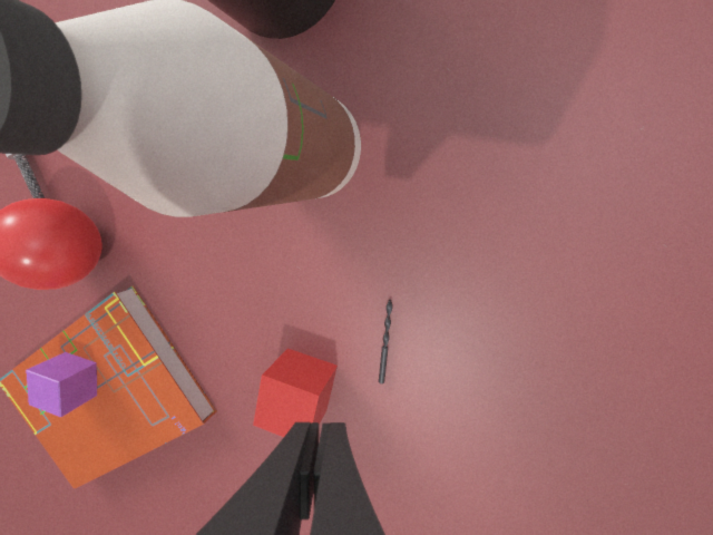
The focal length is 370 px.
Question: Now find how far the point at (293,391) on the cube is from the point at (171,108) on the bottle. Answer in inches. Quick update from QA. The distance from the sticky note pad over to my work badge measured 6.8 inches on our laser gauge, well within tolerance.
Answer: approx. 7.4 inches

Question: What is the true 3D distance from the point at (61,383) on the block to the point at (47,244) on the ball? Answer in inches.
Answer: approx. 4.4 inches

